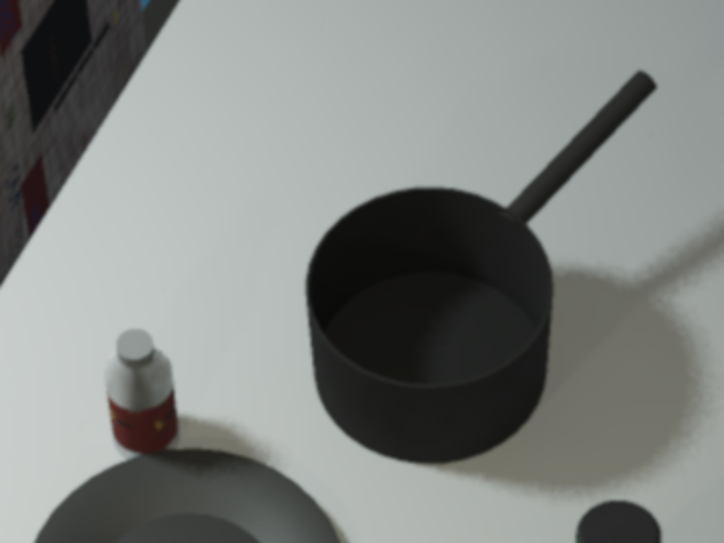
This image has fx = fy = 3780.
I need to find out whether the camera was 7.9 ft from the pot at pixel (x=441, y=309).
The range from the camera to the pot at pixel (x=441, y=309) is 10.4 ft.
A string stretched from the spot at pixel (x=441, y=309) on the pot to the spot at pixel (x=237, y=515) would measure 0.9 ft.
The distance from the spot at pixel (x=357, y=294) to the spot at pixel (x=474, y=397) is 0.7 ft.
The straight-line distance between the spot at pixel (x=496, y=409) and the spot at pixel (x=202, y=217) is 1.1 ft.
